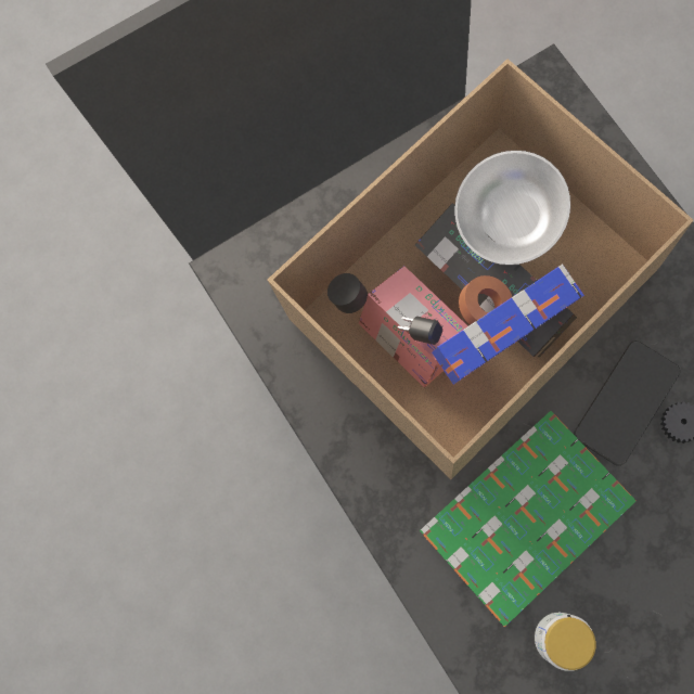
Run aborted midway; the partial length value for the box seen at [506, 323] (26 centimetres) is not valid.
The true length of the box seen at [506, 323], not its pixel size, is 19 centimetres.
